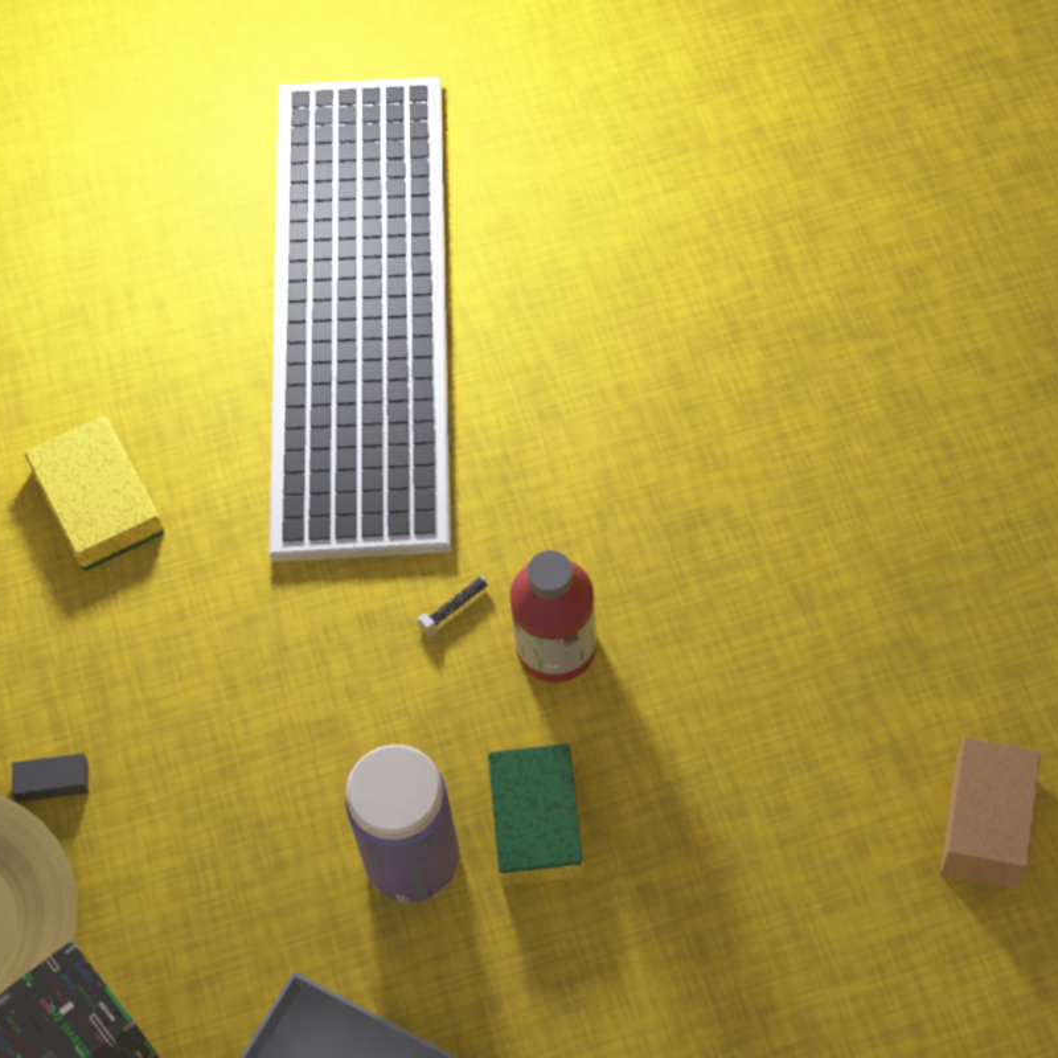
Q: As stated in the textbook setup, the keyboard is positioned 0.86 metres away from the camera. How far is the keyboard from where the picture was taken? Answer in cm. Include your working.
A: Distance from the camera = 86.0 cm (given)
So the depth is 86.0 cm.
